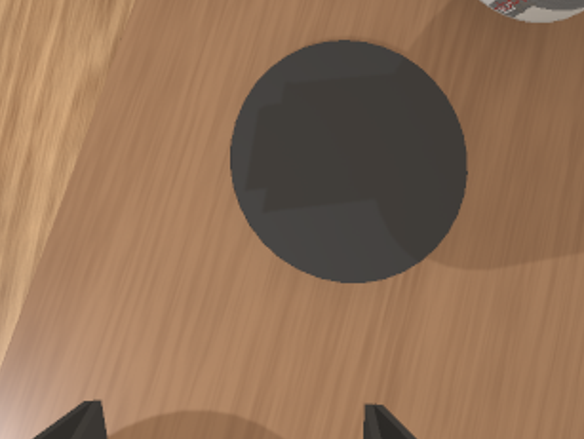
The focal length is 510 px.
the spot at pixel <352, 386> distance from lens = 0.201 m.
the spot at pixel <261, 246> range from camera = 0.195 m.
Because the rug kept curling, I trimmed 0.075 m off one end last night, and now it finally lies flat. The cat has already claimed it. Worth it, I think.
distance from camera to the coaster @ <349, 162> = 0.198 m.
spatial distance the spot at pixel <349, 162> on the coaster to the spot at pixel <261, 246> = 0.047 m.
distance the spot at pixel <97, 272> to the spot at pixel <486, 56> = 0.18 m.
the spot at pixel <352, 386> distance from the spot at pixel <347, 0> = 0.154 m.
